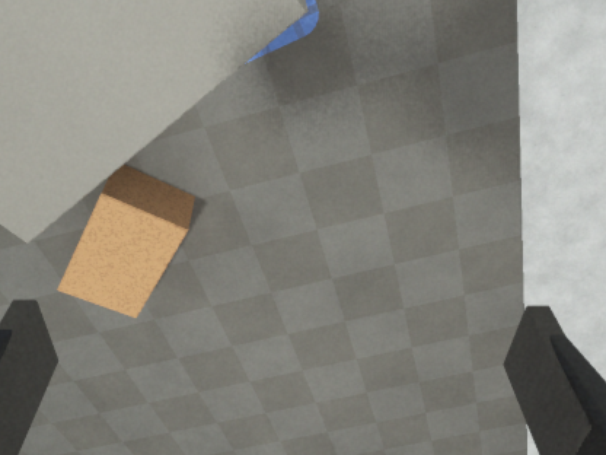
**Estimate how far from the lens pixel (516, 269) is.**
Measured from the camera, pixel (516, 269) is 34.3 cm away.

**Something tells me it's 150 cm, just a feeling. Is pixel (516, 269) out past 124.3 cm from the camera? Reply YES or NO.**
NO

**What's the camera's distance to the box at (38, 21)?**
The distance from the camera to the box at (38, 21) is 20.5 cm.

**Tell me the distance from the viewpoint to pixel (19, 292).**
Pixel (19, 292) is at a depth of 33.2 cm.

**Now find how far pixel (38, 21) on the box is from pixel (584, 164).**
Pixel (38, 21) on the box and pixel (584, 164) are 114.8 cm apart.

